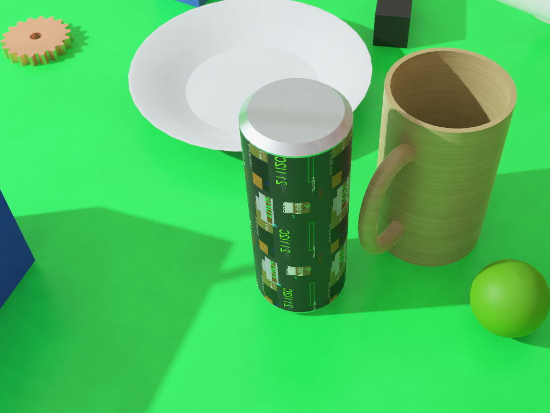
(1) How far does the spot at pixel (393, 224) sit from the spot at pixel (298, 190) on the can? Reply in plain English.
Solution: The Euclidean distance from the spot at pixel (298, 190) on the can to the spot at pixel (393, 224) measures 0.103 m.
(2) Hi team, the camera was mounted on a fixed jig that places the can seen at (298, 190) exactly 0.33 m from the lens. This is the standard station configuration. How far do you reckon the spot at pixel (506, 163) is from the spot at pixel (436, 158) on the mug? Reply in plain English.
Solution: Going straight from the spot at pixel (436, 158) on the mug to the spot at pixel (506, 163) covers 0.142 m.
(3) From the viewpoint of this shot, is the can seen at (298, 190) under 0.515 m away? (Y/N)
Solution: Y.
